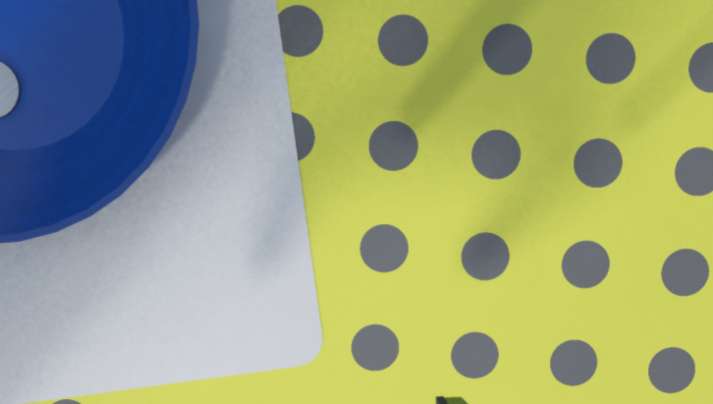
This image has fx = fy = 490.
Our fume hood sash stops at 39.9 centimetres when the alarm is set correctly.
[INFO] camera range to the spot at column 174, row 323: 20.7 centimetres
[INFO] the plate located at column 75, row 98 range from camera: 19.4 centimetres
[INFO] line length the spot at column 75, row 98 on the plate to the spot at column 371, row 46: 12.2 centimetres
